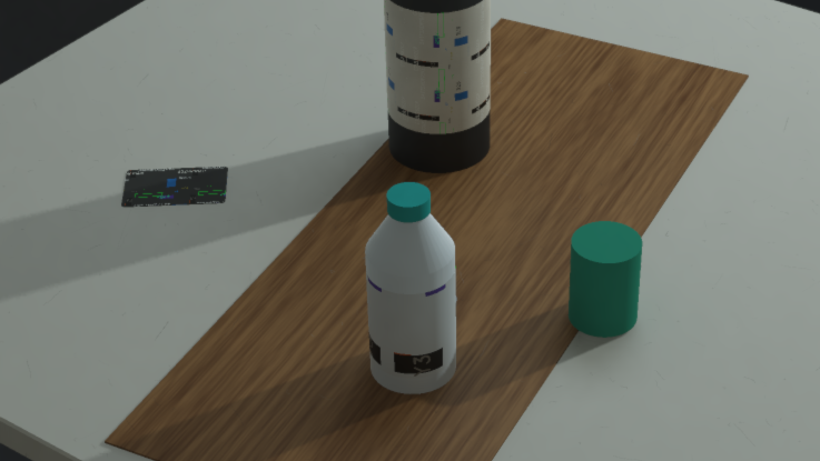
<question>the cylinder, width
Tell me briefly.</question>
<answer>I'd say 0.052 m.</answer>
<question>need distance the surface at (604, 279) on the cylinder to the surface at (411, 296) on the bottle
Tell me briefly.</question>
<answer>I get 0.157 m.</answer>
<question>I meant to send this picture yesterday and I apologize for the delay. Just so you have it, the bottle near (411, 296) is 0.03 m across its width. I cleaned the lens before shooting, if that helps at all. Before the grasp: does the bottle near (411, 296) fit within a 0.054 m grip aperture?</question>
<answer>Yes</answer>
